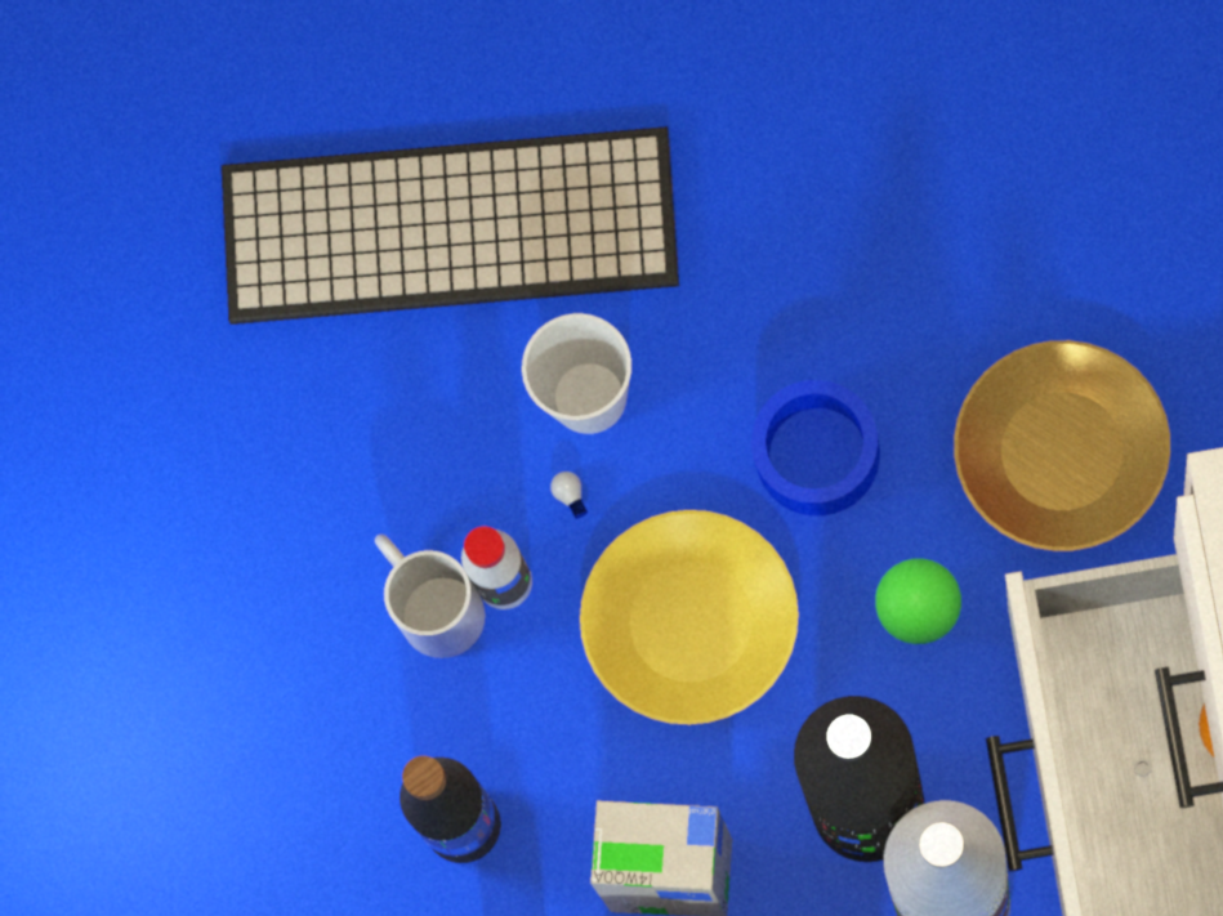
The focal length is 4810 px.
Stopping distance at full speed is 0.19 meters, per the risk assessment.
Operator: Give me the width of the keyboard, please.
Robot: ~0.13 meters
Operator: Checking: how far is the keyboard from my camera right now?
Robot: ~3.82 meters
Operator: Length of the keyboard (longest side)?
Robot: ~0.36 meters
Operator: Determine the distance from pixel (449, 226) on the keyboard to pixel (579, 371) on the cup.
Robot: ~0.16 meters
